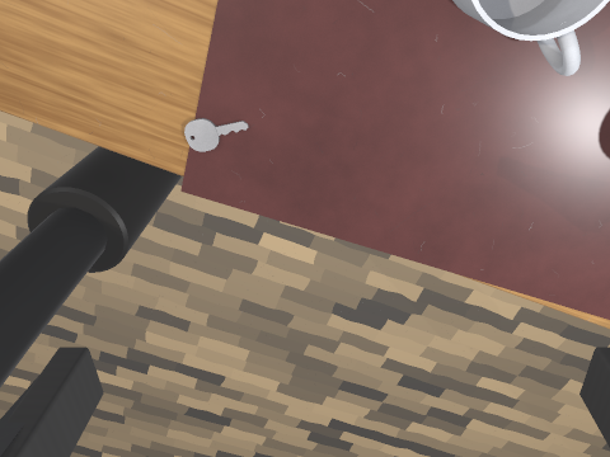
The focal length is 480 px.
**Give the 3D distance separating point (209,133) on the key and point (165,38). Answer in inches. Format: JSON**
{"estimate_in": 3.1}

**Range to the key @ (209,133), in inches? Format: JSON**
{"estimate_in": 15.8}

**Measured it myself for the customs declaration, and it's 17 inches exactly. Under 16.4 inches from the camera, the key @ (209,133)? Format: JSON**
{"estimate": false}

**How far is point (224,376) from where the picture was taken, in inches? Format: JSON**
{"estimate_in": 62.2}

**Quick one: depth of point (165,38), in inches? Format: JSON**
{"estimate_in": 15.7}

